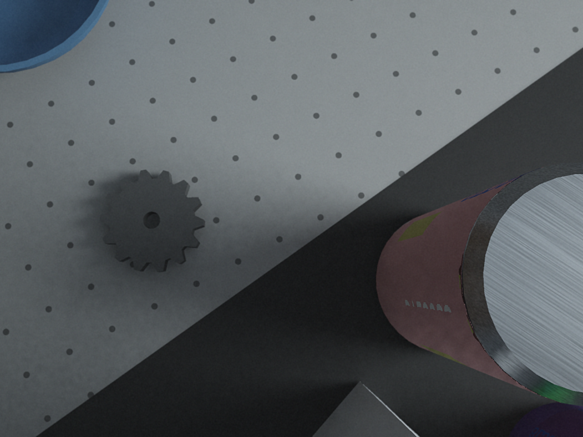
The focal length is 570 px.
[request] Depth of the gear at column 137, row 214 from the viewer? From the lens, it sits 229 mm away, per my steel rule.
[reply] 229 mm
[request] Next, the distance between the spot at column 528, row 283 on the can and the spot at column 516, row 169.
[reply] 126 mm
